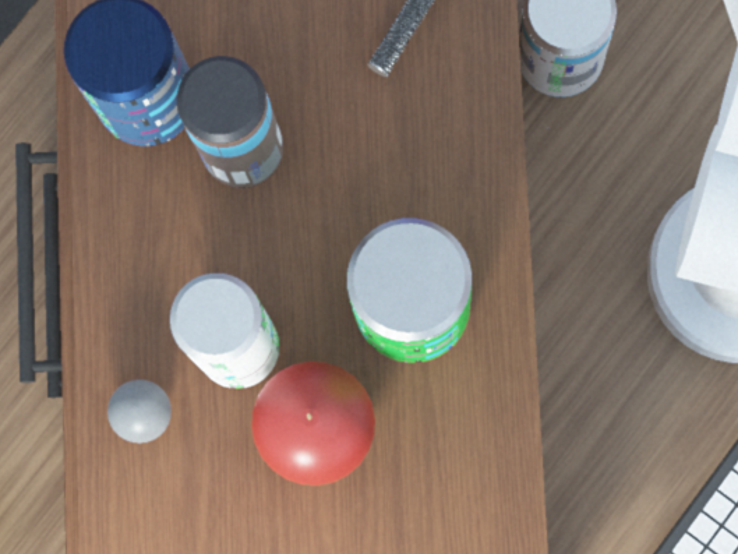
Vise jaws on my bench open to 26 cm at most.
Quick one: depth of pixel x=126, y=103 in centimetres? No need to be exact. It's about 122 cm away.
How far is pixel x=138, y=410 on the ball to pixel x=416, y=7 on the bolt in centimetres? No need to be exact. Estimated: 32 cm.
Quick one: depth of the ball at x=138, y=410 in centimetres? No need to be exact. The depth is 126 cm.
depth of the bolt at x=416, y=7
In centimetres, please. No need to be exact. 132 cm from the camera.
